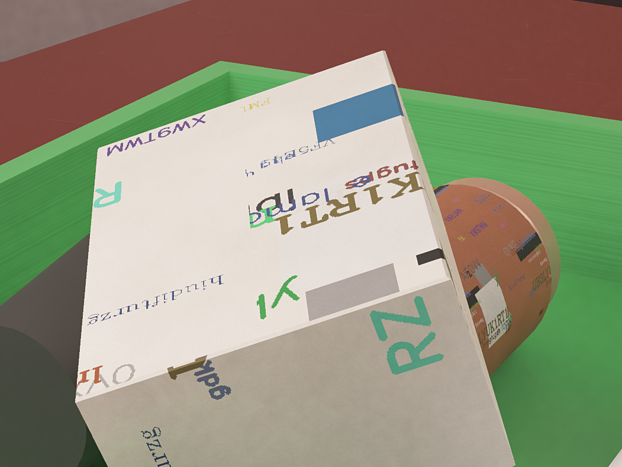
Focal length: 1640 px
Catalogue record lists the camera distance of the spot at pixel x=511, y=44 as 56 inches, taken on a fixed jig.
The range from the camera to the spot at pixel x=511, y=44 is 56 inches.
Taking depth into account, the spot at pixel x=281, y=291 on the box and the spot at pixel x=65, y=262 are 9 inches apart.
